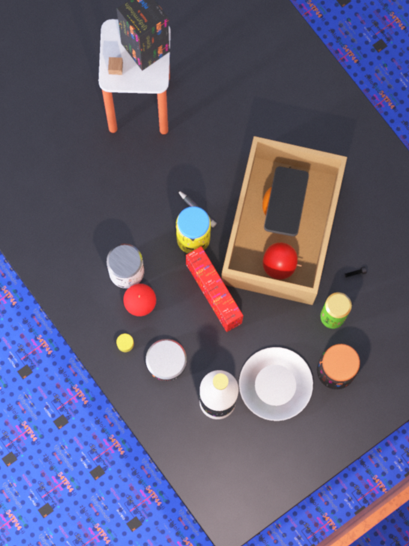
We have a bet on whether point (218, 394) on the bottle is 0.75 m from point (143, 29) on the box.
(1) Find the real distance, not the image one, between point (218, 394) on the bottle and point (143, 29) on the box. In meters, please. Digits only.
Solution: 0.72
